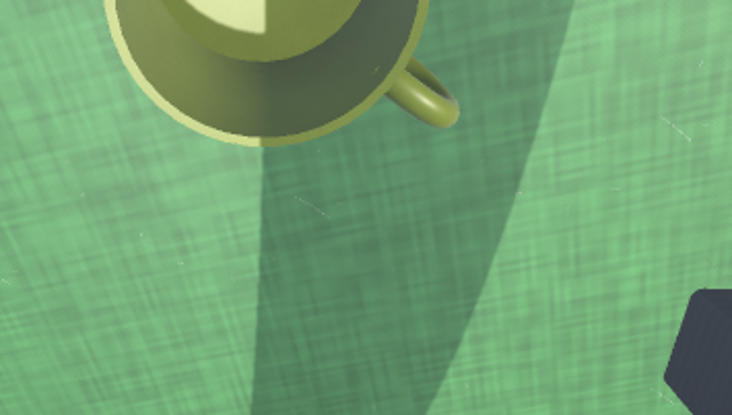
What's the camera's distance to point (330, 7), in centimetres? About 26.9 cm.
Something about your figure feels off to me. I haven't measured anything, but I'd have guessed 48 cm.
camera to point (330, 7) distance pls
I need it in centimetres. About 26.9 cm.
